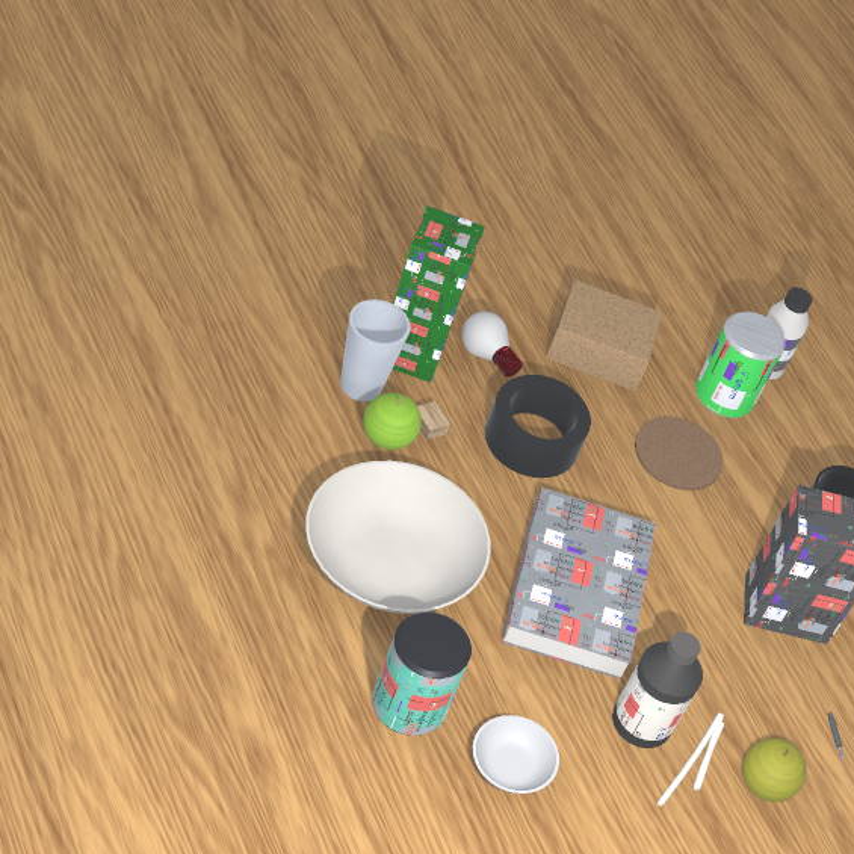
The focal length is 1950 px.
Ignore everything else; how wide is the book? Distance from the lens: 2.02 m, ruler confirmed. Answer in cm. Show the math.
Depth = 202.0 cm (given)
Opposite edges: (519, 568), (641, 598)
Size in the image = √((641 - 519)² + (598 - 568)²) = 126 px
True size = depth × size in the image / focal length = 202.0 × 126 / 1950 = 13.1 cm
